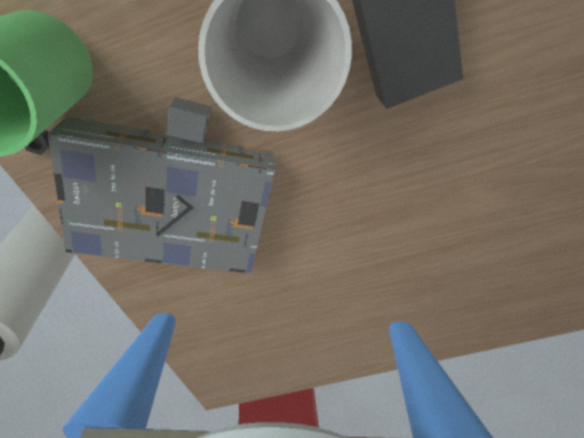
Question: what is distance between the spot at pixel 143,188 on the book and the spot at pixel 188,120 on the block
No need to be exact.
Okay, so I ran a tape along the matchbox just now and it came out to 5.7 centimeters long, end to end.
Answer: Roughly 7 centimeters.

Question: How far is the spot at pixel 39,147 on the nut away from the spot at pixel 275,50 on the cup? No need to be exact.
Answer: Roughly 21 centimeters in a straight line.

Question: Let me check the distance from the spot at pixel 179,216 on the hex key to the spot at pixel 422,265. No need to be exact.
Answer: roughly 28 centimeters

